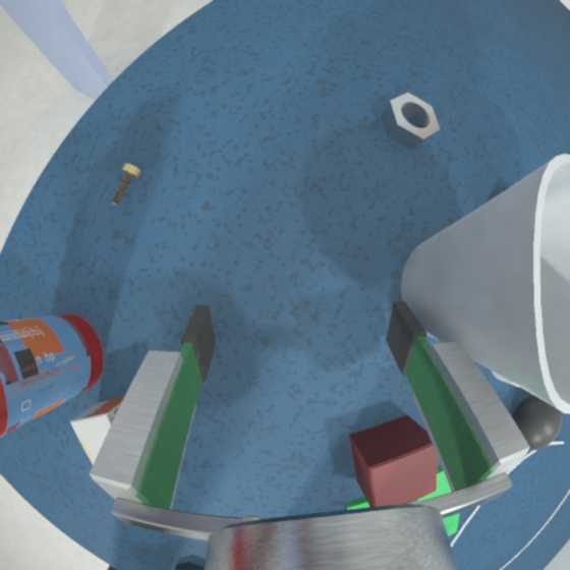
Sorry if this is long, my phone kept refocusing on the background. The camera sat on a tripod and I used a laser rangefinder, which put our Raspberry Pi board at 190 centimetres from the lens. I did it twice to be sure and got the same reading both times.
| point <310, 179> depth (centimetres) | 16 |
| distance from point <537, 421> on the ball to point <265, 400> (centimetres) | 19 |
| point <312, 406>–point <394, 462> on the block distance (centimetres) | 6 |
